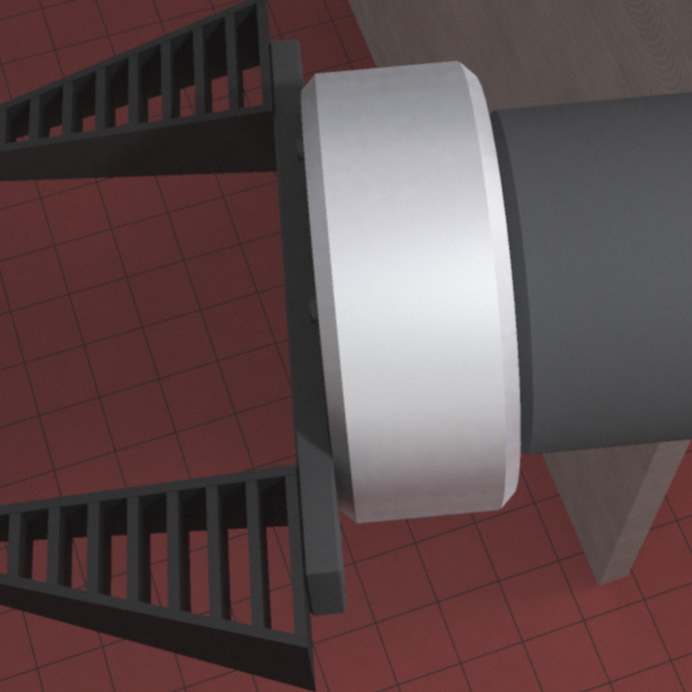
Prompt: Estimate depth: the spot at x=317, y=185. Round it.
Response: 0.25 m

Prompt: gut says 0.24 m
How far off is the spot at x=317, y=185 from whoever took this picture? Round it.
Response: 0.25 m

